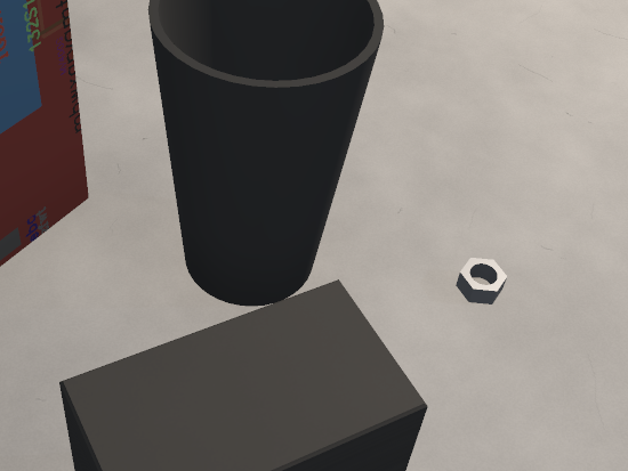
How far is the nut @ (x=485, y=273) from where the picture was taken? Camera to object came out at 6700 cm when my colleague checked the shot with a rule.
I think there's been a mix-up: it looks like 38 cm, not 6700 cm.
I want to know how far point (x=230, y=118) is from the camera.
29 cm
